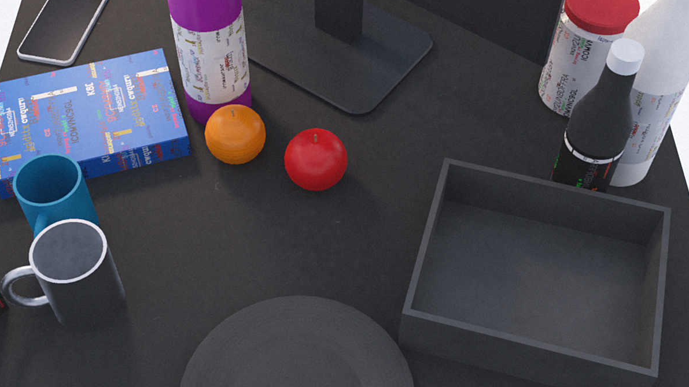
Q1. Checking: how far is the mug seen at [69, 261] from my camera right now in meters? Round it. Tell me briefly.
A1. Looks like 0.9 m.

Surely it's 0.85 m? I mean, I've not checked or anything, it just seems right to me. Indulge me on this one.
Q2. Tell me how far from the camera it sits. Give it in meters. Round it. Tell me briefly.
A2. About 0.9 m from the camera.

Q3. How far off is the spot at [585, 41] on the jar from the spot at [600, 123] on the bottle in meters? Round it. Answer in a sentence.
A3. I'd say 0.15 m.

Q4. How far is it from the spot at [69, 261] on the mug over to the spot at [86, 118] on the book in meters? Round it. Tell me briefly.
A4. Roughly 0.19 m.

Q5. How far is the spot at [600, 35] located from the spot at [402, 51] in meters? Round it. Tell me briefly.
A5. Somewhere around 0.25 m.

